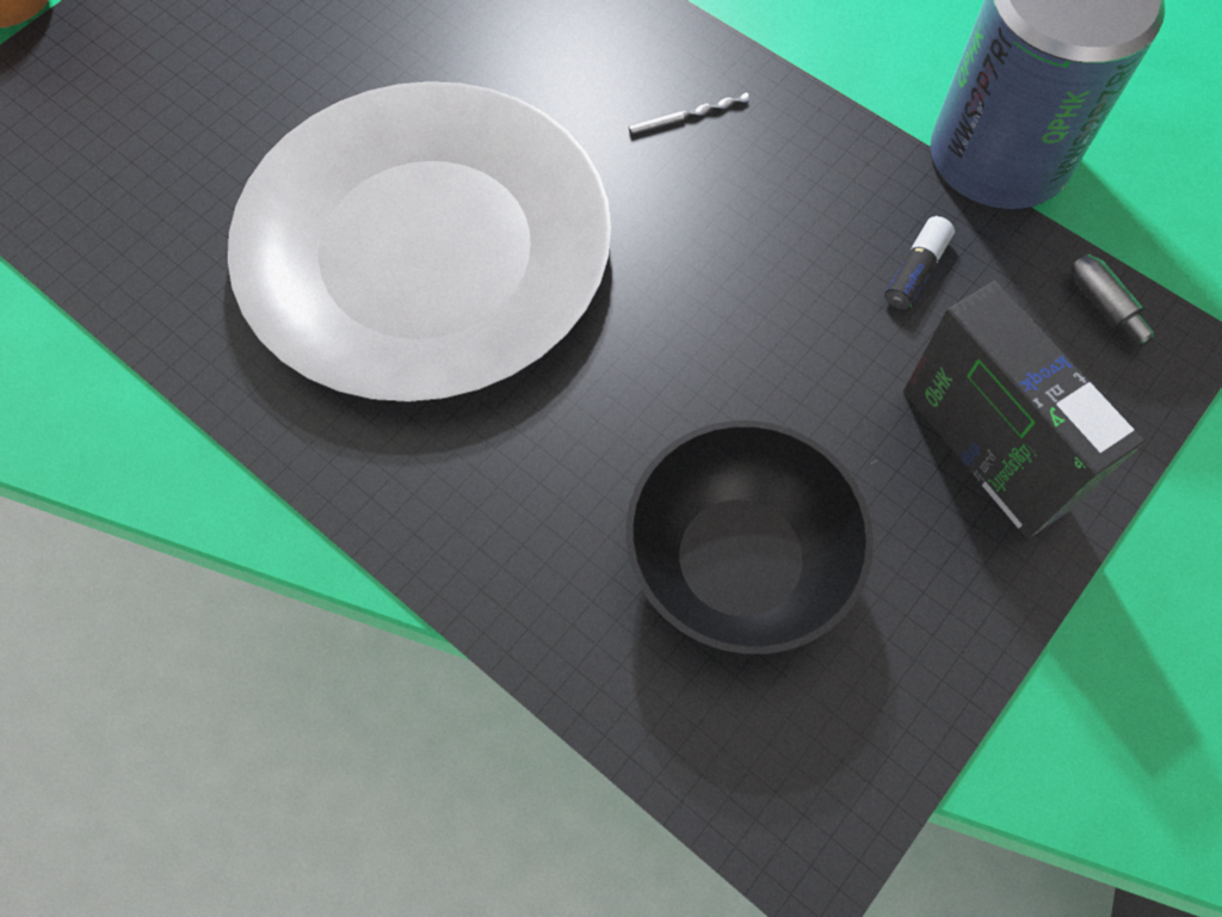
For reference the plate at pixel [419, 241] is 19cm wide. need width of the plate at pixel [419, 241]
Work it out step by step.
Physical size = 19.0 cm (your figure)
So the width is 19.0 cm.
